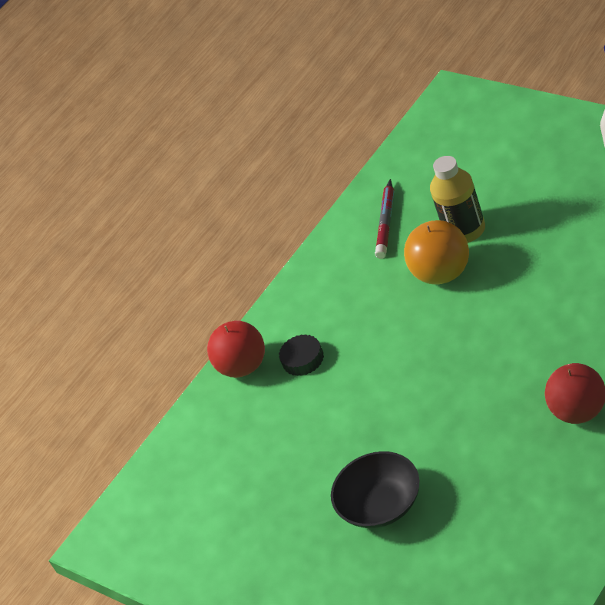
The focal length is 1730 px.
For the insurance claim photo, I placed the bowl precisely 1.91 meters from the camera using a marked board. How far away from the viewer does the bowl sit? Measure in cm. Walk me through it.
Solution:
Depth = 191.0 cm (given)
No estimate is needed, so the answer is 191.0 cm.
